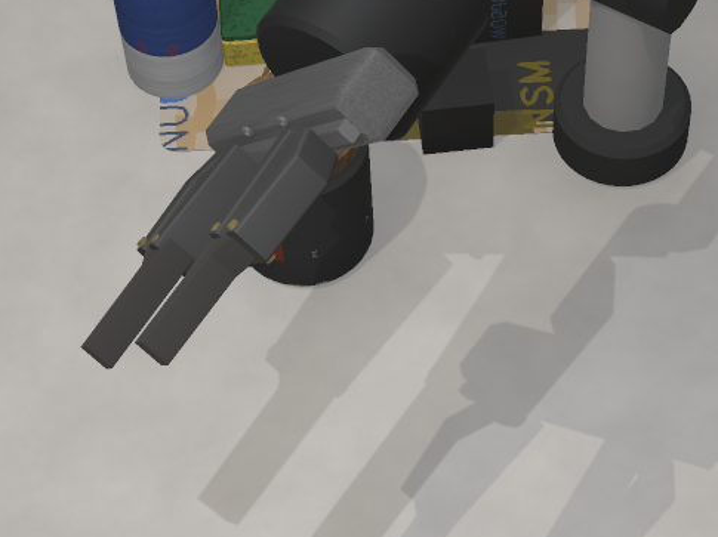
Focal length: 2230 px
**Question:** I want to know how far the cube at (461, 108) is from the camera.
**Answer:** 129.9 cm

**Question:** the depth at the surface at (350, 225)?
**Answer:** 124.6 cm

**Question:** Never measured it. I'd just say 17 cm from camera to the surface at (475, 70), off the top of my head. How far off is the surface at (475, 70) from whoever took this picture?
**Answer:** 131.2 cm

